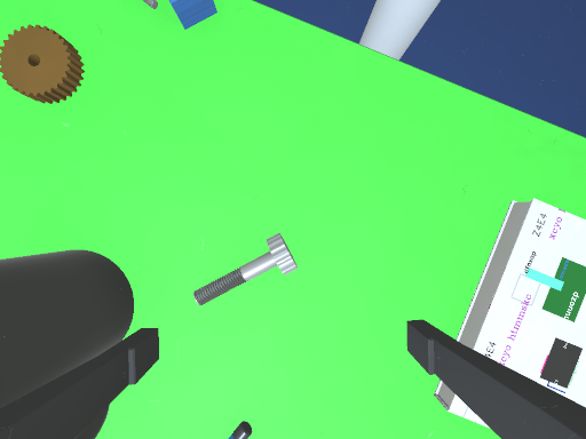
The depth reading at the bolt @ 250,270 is 7.6 in.
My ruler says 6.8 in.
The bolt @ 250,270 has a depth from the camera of 6.8 in.
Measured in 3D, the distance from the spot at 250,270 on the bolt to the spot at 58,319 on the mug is 3.7 in.
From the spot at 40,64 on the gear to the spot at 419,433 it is 13.8 in.
